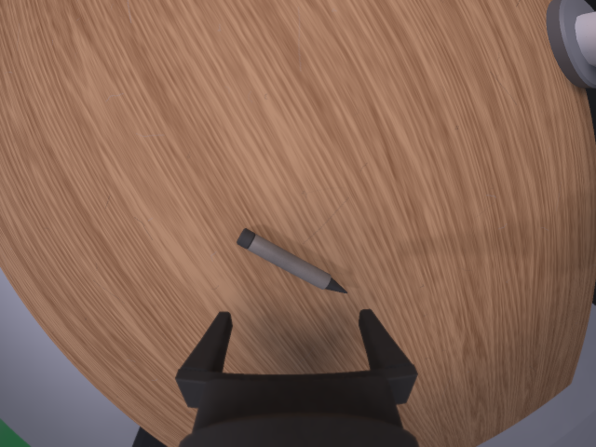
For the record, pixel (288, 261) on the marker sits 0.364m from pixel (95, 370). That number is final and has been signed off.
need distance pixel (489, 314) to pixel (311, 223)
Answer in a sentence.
It comes to 0.267m.
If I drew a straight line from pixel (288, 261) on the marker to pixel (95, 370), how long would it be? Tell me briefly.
0.364m, going by the figure you gave.
